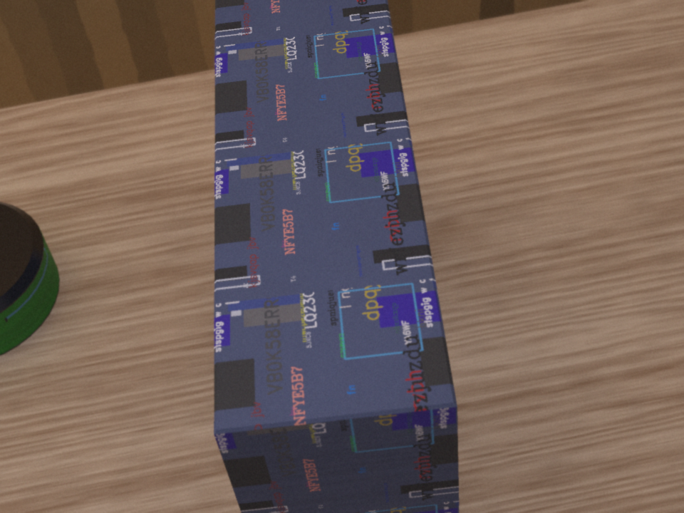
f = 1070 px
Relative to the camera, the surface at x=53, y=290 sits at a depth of 0.535 meters.
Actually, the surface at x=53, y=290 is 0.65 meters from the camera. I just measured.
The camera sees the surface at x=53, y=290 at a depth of 0.65 meters.
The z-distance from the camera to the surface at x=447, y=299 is 0.633 meters.
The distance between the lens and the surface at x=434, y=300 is 0.325 meters.
